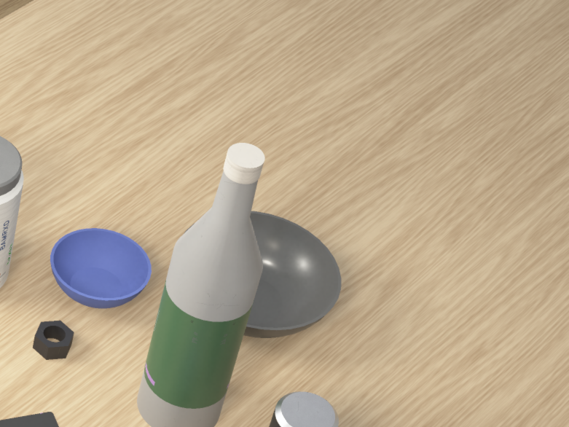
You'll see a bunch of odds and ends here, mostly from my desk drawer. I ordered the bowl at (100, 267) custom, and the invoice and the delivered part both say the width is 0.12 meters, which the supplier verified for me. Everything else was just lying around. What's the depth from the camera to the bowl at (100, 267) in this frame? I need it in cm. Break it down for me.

True span = 12.0 cm (as stated)
Edge pixels: (52, 268), (151, 268)
Span in pixels = 151 - 52 = 99 px
Focal length ≈ 1920 px
Distance from the camera = focal length · true span / span in pixels = 1920 · 12.0 / 99 = 232.7 cm
